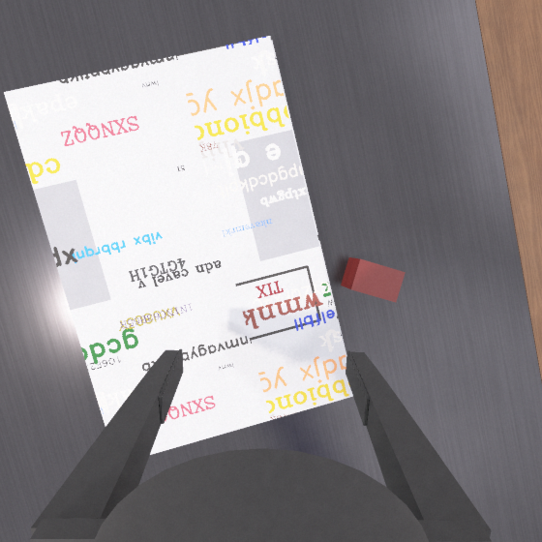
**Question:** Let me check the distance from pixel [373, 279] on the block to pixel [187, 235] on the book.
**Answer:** 4.4 inches.

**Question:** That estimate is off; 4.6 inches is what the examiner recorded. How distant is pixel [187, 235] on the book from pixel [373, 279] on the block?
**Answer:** 4.6 inches.

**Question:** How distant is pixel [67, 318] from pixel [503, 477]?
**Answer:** 12.8 inches.

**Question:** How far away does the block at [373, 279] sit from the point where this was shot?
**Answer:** 9.9 inches.

